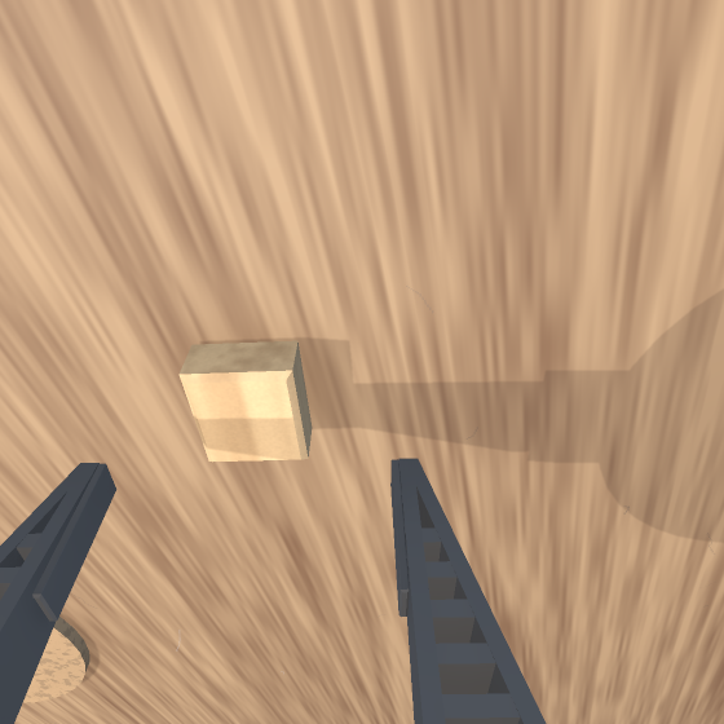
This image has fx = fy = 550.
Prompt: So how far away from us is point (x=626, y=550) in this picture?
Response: 6.1 inches

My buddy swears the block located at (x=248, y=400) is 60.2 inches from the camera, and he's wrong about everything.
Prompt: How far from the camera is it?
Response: 4.2 inches

